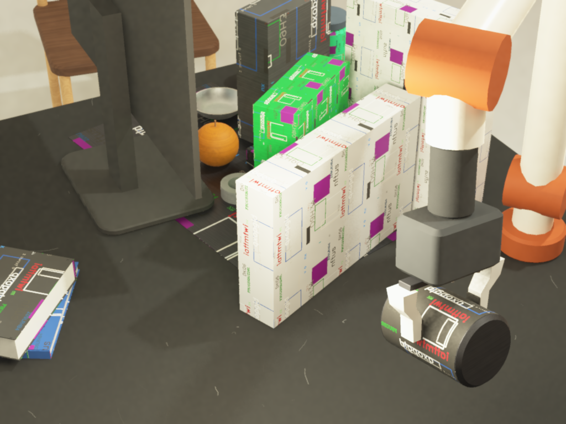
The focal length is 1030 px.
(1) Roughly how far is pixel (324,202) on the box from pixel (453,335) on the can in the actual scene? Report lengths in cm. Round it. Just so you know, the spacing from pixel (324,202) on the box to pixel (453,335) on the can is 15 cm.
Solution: 15 cm.
